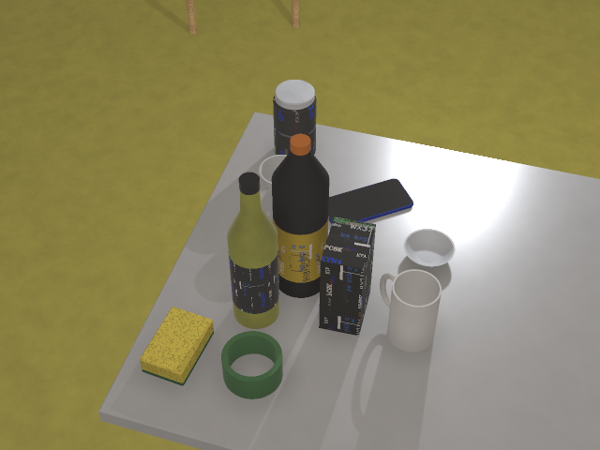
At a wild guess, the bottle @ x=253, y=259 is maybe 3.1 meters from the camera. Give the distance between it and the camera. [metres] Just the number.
1.43
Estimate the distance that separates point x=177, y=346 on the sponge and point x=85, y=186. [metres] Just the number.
1.59
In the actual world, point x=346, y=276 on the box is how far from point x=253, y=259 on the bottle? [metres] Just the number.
0.14
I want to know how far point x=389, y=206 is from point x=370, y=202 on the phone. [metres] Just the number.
0.04
